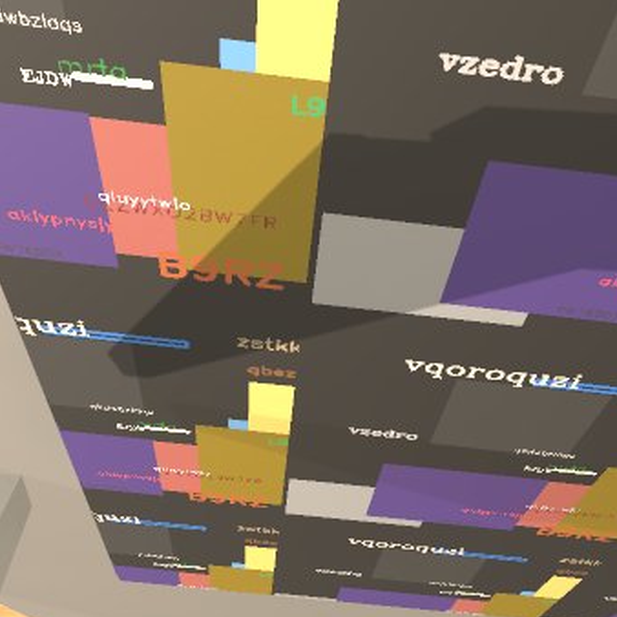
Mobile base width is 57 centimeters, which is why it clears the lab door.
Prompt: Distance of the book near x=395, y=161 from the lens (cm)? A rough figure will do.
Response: 7

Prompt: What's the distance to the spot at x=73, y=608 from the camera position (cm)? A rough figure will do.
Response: 31

